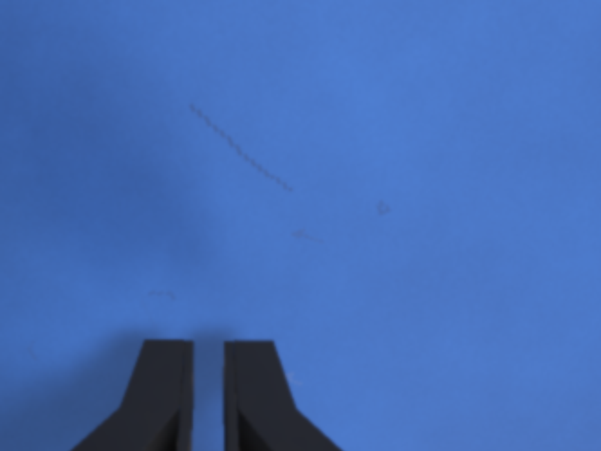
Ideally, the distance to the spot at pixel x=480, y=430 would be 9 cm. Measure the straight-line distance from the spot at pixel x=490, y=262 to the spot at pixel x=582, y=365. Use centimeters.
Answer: 3.5 cm
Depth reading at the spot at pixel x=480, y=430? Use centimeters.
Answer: 15.5 cm
